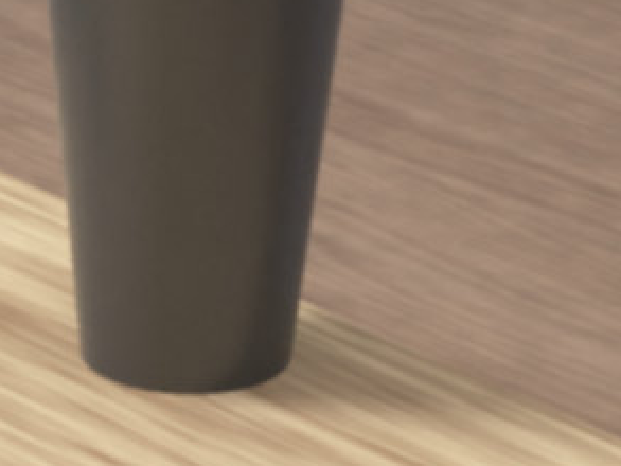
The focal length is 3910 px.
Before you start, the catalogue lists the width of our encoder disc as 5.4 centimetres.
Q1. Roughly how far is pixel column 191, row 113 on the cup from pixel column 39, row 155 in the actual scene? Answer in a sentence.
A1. Measured point to point, pixel column 191, row 113 on the cup and pixel column 39, row 155 are 276 centimetres apart.

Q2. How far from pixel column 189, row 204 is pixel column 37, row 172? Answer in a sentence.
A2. Pixel column 37, row 172 and pixel column 189, row 204 are 270.7 centimetres apart.

